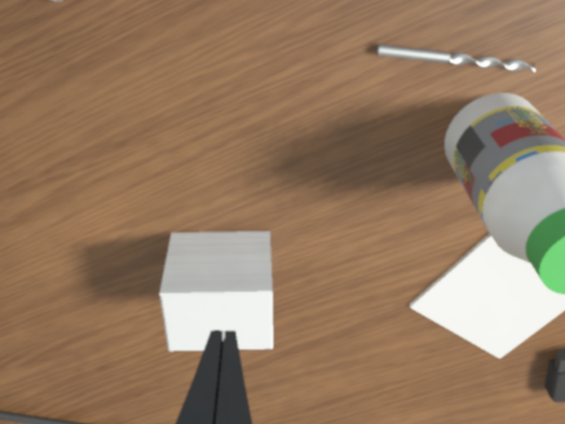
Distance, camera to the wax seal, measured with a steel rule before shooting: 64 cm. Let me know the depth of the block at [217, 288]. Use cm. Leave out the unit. 26.7
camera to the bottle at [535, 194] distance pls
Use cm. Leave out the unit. 21.2
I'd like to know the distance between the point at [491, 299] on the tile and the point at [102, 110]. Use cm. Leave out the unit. 23.6
